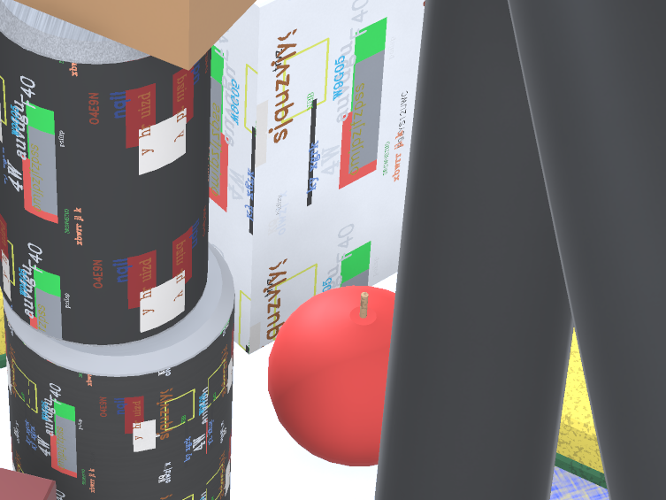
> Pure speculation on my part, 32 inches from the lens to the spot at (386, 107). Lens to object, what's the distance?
37.8 inches
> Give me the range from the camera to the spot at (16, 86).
30.4 inches
